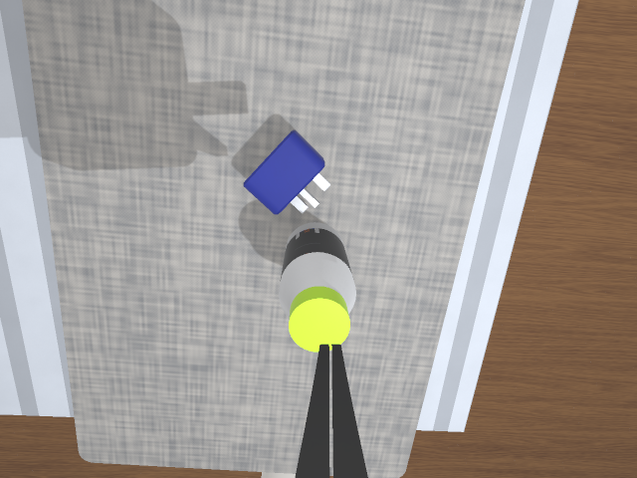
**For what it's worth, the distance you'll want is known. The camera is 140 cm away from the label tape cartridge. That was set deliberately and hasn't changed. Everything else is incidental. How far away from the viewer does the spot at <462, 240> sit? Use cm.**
27.6 cm

